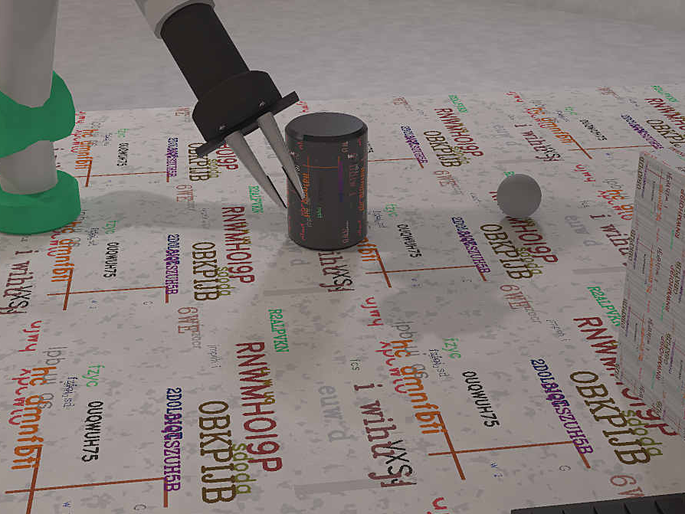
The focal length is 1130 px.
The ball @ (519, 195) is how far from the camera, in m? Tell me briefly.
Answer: 1.063 m from the camera.
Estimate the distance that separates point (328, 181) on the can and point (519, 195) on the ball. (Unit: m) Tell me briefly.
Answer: Straight line: 0.193 m.
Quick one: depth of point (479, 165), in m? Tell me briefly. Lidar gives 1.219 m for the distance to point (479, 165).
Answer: Using the given value, 1.219 m.
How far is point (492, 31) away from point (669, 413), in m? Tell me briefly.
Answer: I get 3.582 m.
